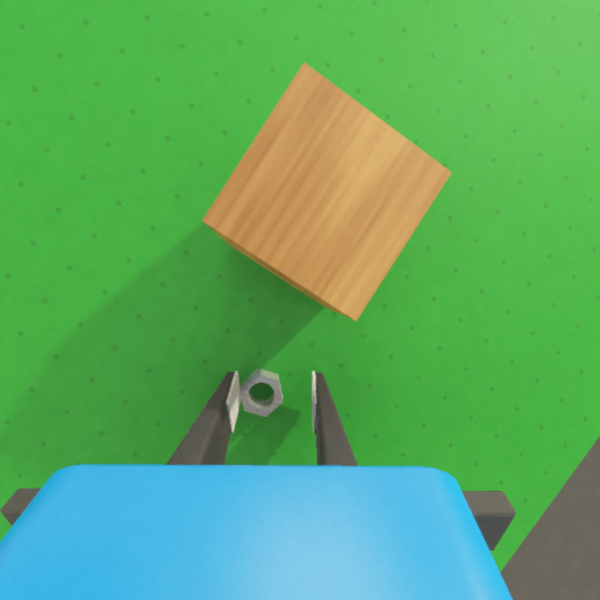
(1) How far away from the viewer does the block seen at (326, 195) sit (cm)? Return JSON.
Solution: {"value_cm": 8}
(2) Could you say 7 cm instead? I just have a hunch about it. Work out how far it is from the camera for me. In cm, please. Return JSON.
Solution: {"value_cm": 8}
